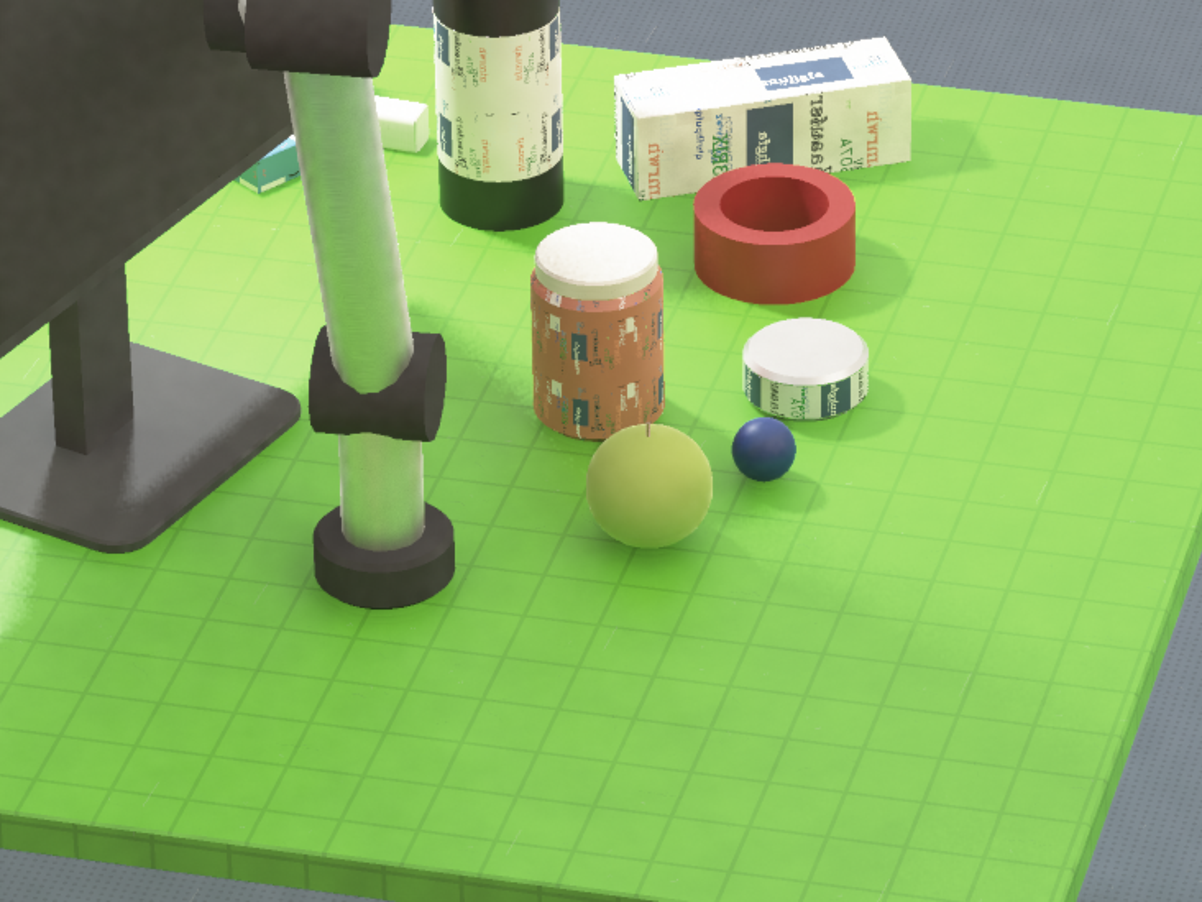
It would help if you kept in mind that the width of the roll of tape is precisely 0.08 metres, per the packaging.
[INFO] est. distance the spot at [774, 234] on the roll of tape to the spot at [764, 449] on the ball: 0.19 metres.
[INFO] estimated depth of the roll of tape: 3.87 metres.
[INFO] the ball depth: 3.72 metres.
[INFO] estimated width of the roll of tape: 0.08 metres.
